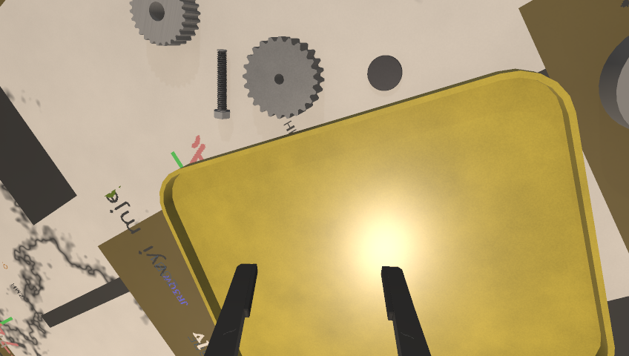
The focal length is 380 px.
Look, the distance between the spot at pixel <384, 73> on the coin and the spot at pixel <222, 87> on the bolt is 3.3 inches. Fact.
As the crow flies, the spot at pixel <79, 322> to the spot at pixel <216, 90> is 9.5 inches.
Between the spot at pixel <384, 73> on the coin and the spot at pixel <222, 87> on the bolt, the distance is 3.3 inches.
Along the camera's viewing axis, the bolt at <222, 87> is 7.8 inches out.
